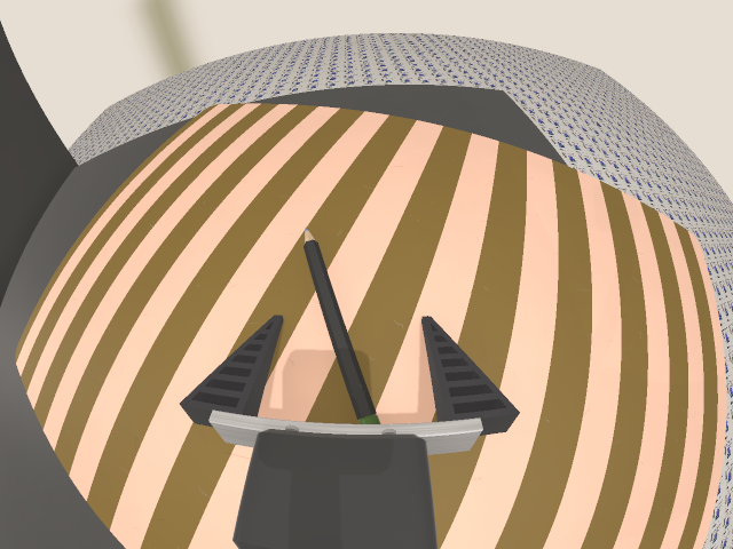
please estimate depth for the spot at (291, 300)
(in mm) ~173 millimeters
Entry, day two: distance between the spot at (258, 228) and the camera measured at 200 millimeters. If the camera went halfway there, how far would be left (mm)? 100 millimeters
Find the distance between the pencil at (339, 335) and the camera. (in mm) ~146 millimeters
